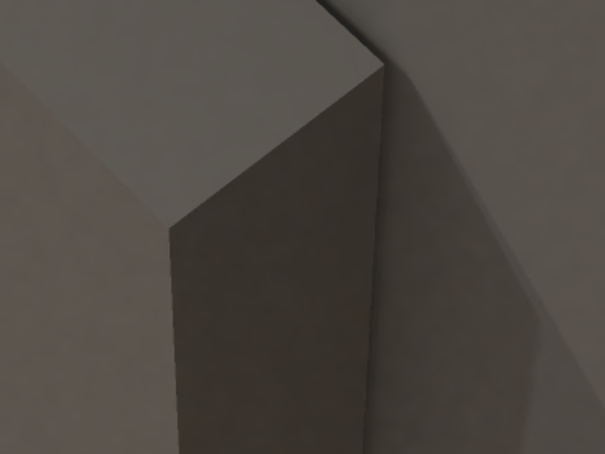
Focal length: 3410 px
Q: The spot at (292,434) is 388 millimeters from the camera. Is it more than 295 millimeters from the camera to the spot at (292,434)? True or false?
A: true
